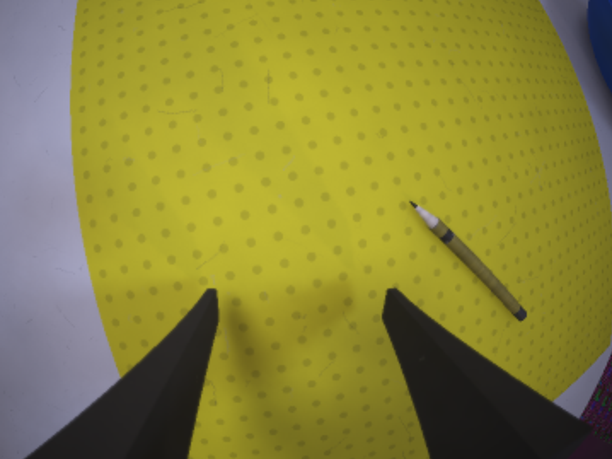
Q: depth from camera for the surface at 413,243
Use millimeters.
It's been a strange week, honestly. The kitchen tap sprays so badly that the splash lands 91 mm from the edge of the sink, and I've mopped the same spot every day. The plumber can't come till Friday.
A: About 142 mm
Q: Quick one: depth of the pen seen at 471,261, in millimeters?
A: About 140 mm
